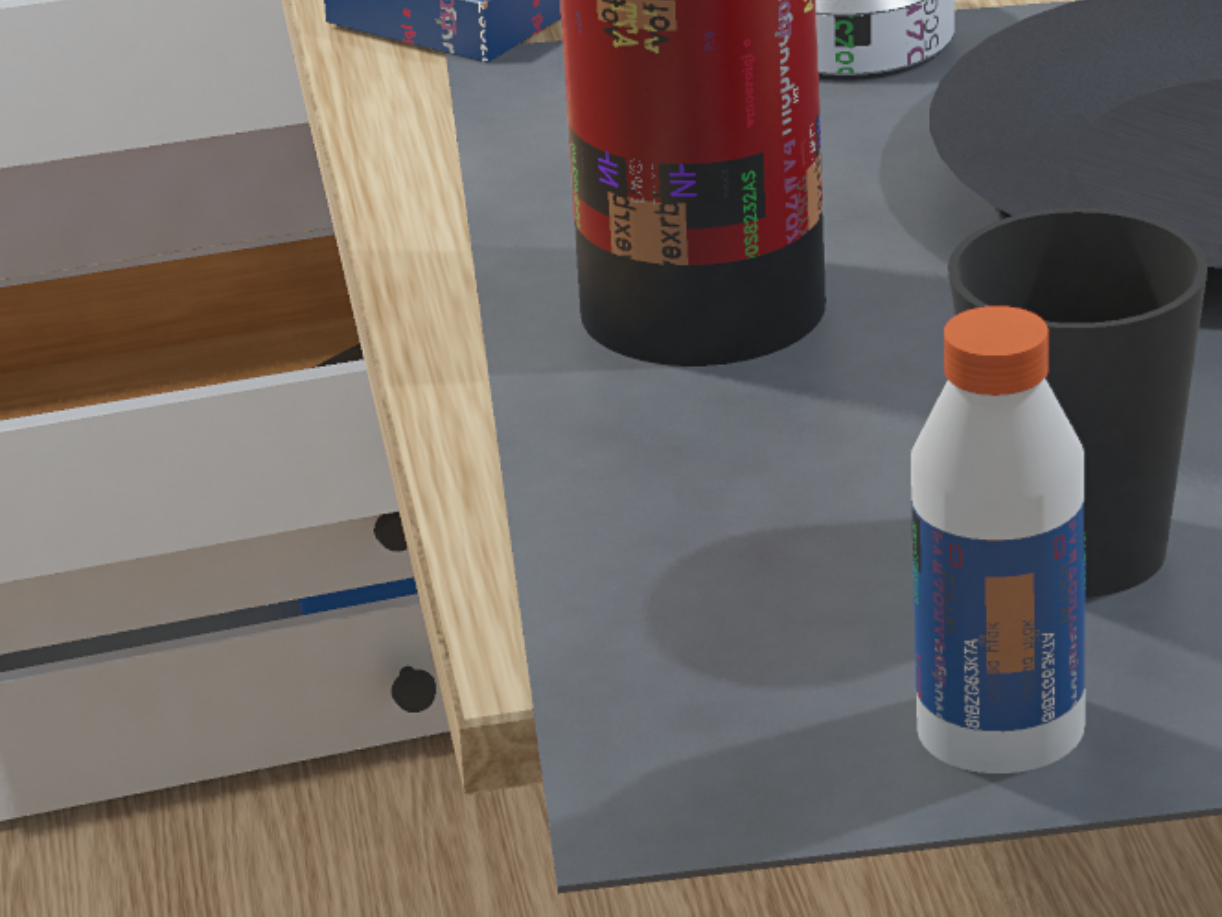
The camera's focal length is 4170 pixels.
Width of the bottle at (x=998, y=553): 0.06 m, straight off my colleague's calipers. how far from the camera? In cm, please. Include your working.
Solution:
Physical span = 6.0 cm (given)
Endpoints: (913, 539), (1083, 539)
Span in the image = 1083 - 913 = 170 px
Distance from the camera = focal length · physical span / span in the image = 4170 · 6.0 / 170 = 147.2 cm
